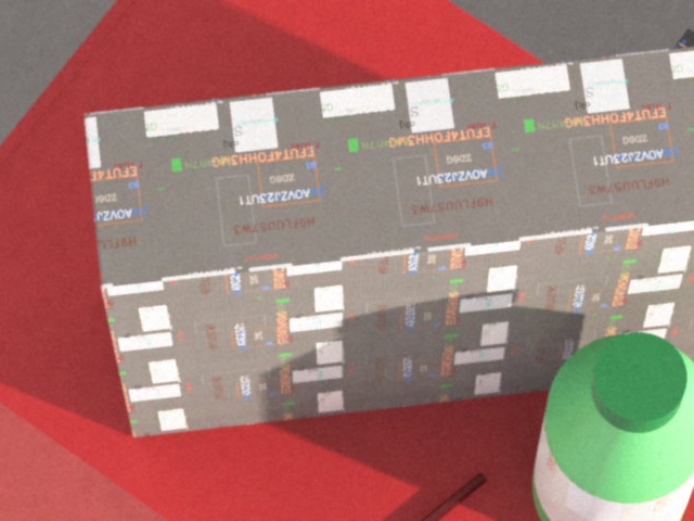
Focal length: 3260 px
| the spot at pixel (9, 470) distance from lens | 127.6 cm |
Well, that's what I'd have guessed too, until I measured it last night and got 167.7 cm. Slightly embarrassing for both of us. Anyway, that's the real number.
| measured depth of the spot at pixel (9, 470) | 167.7 cm |
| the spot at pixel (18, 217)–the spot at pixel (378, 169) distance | 27.9 cm |
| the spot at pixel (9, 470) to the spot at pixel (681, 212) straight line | 47.2 cm |
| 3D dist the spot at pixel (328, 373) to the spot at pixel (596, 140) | 19.4 cm |
